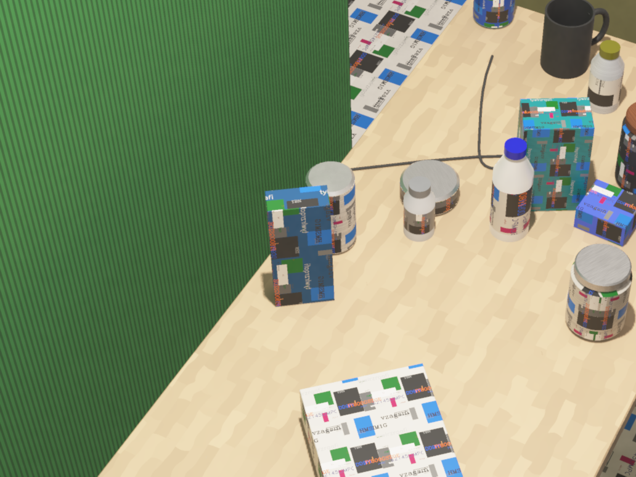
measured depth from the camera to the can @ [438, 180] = 2.11 m
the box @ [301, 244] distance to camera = 1.92 m
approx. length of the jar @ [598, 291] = 0.13 m
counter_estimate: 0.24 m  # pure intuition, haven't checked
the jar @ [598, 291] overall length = 0.13 m
